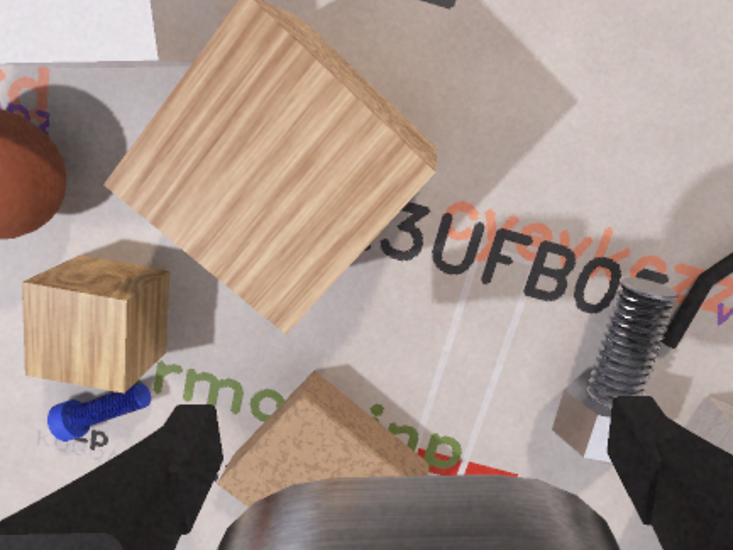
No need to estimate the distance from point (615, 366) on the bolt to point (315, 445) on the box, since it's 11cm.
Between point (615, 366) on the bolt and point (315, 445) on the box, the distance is 11cm.
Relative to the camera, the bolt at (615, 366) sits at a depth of 20.7cm.
